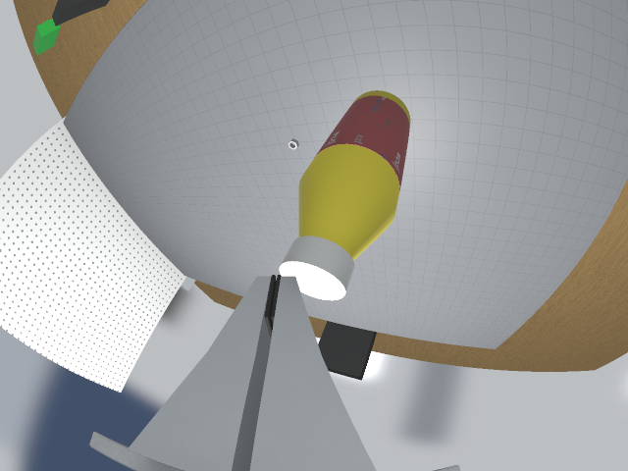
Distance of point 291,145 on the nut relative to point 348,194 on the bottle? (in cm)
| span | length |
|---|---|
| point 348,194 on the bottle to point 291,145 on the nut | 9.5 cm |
9.5 cm
